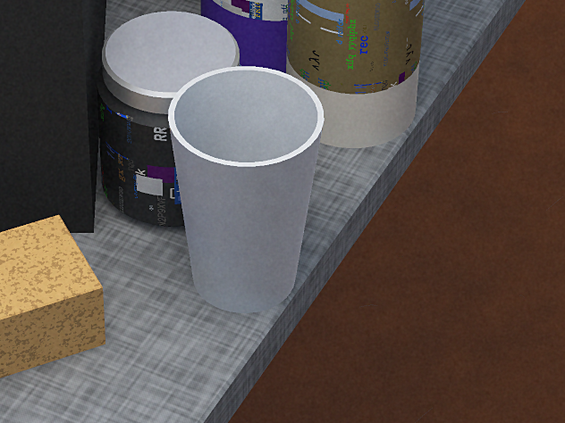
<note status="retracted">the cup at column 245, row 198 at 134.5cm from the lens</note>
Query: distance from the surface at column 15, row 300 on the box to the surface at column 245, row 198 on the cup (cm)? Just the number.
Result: 12.6
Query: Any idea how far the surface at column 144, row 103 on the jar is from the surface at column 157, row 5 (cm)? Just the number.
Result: 21.8
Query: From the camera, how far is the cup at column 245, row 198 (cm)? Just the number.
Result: 110.2
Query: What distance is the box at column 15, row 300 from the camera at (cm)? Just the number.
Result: 111.3
